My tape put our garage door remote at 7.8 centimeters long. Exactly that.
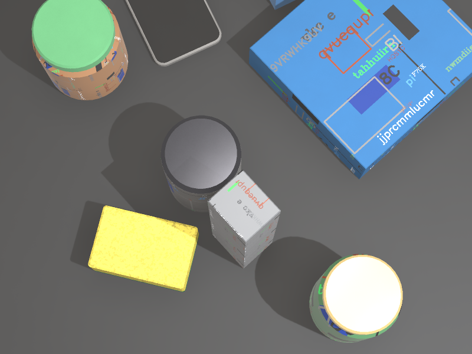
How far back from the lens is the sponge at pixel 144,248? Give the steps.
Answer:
True size ≈ 9.7 cm
Opposite edges: (95, 236), (192, 260)
Apparent size = √((192 - 95)² + (260 - 236)²) = 100 px
Focal length ≈ 970 px
Distance from the camera = focal length · true size / apparent size = 970 · 9.7 / 100 = 94.1 cm
